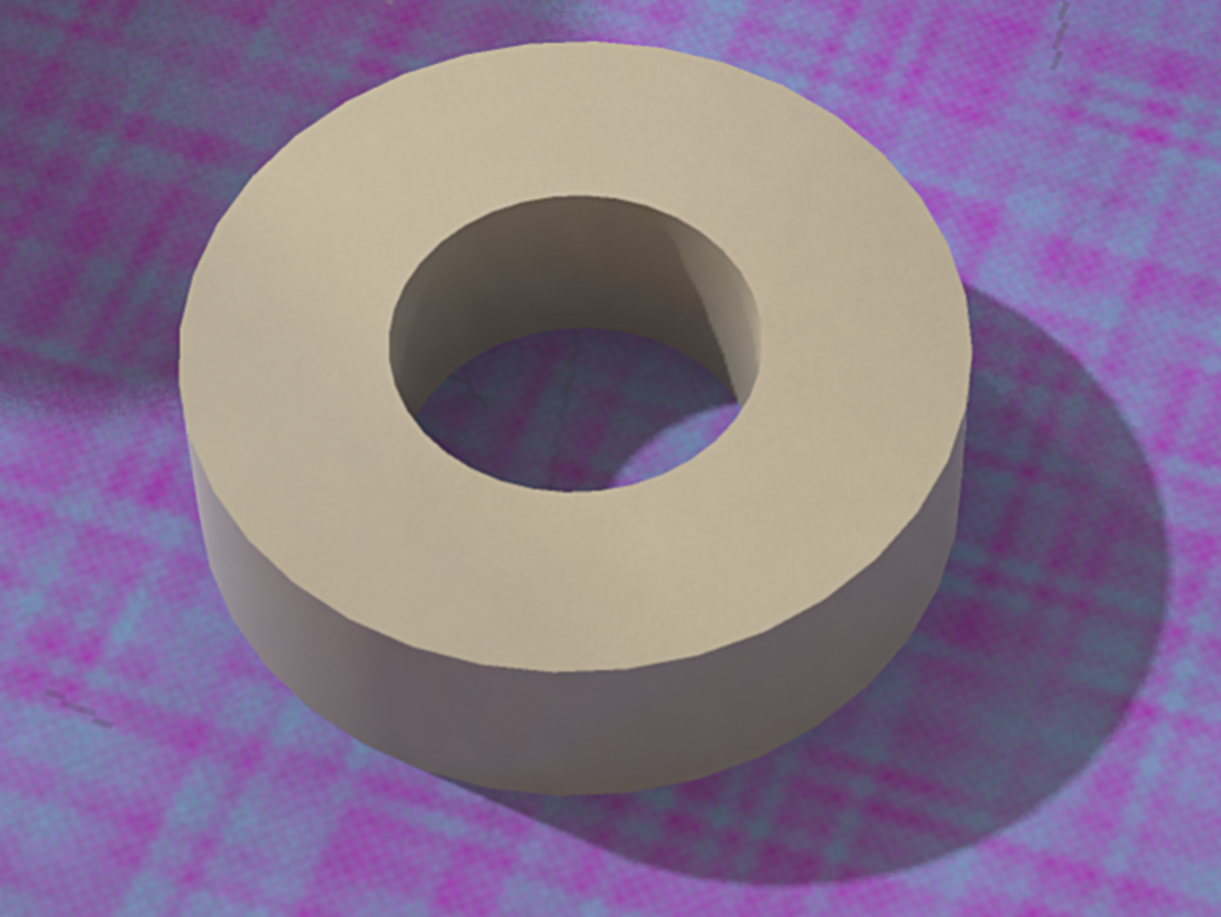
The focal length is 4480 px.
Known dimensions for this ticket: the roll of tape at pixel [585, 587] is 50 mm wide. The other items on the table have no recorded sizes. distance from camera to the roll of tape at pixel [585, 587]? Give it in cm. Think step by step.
Actual size = 5.0 cm (your figure)
Opposite edges: (180, 386), (964, 450)
Apparent size = sqrt((964 - 180)^2 + (450 - 386)^2) = 787 px
Depth = focal length * actual size / apparent size = 4480 * 5.0 / 787 = 28.5 cm
